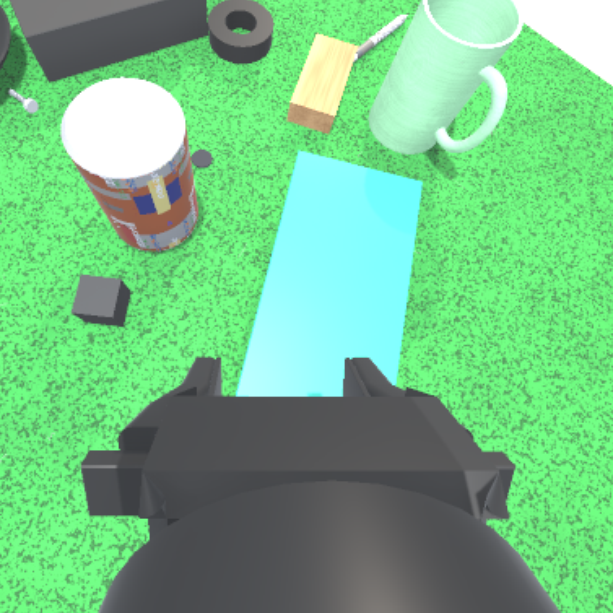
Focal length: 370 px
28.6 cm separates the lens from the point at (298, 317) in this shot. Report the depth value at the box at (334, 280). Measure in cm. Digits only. 30.1
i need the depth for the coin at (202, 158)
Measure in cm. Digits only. 36.5
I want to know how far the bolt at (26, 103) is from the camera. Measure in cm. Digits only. 33.1
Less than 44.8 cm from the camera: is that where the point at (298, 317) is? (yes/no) Yes.
